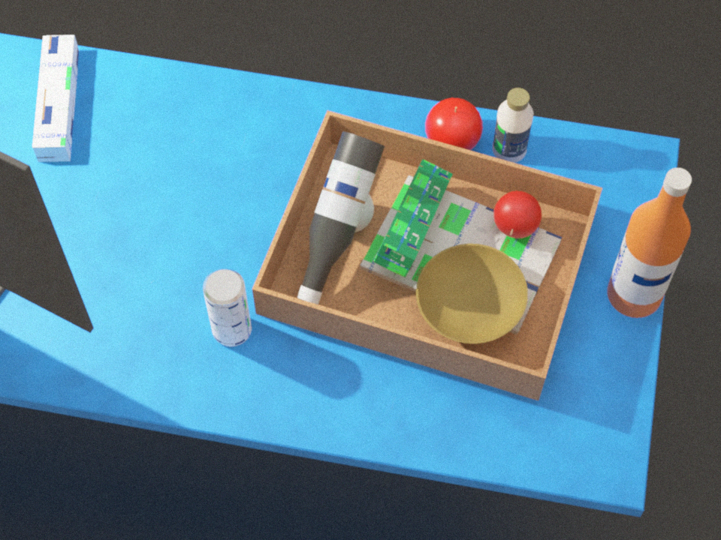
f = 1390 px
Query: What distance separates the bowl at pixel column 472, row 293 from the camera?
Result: around 190 centimetres
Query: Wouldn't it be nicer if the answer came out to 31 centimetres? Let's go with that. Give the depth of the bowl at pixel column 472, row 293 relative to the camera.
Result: around 190 centimetres
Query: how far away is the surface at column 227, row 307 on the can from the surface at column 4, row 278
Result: around 28 centimetres
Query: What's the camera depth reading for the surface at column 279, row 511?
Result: around 244 centimetres
